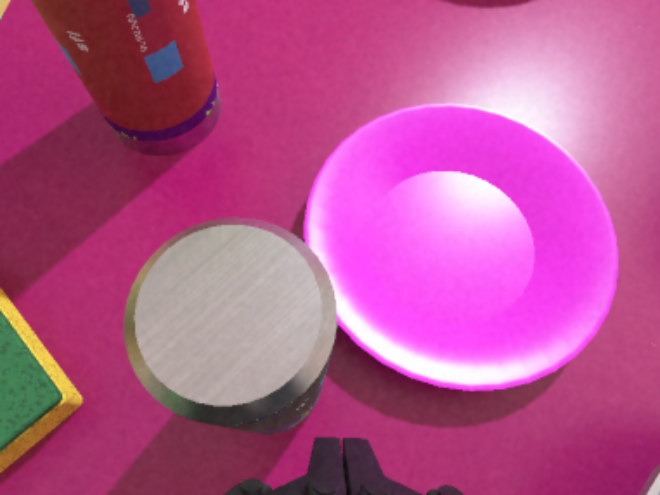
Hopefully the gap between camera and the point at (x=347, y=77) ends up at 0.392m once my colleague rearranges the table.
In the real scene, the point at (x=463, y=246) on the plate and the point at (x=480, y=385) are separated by 0.077m, point to point.
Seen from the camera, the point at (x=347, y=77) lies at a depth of 0.312m.
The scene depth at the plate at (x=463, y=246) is 0.266m.
